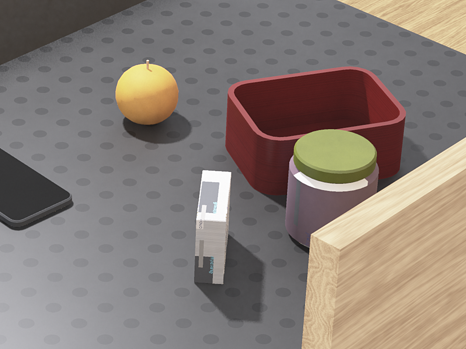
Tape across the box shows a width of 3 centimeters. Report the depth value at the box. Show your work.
True size = 3.0 cm, as given
Edges: (196, 226), (227, 228)
Size in the image = √((227 − 196)² + (228 − 226)²) = 31 px
Focal length ≈ 1720 px
Distance = focal length × true size ÷ size in the image = 1720 × 3.0 ÷ 31 = 166.5 cm
